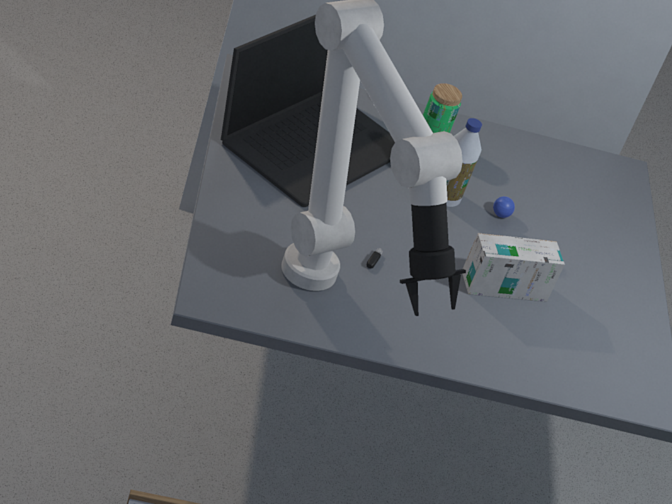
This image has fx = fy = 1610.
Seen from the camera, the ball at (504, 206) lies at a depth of 10.6ft.
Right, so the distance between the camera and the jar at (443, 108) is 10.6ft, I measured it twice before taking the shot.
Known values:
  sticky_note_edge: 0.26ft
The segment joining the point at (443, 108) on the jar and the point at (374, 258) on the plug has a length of 1.4ft.
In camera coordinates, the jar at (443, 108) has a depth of 10.6ft.
